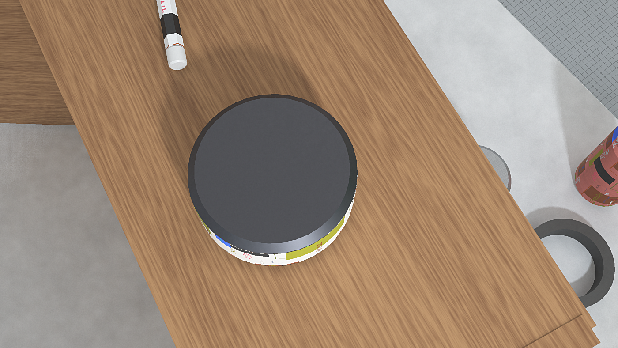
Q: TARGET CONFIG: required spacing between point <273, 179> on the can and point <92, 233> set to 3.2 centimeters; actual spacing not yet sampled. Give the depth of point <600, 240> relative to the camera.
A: About 78.9 centimeters.
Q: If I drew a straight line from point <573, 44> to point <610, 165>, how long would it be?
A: The distance is about 121.1 centimeters.
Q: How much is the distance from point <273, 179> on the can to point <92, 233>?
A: Close to 52.2 centimeters.
